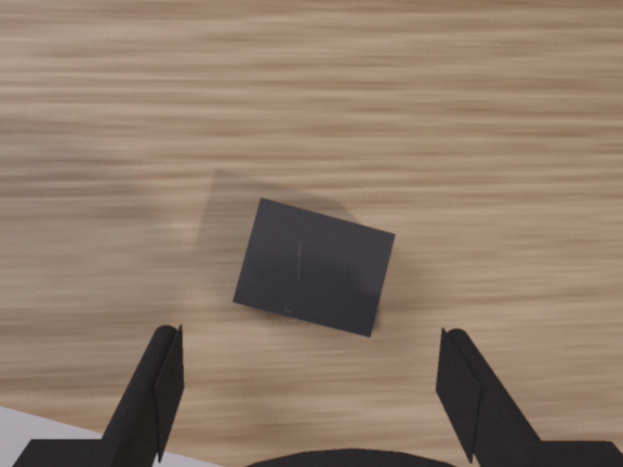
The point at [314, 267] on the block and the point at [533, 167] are 10 cm apart.
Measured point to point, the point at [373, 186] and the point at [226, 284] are 7 cm apart.
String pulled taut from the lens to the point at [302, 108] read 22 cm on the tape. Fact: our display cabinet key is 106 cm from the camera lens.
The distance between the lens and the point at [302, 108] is 22 cm.
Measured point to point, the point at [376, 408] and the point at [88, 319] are 11 cm apart.
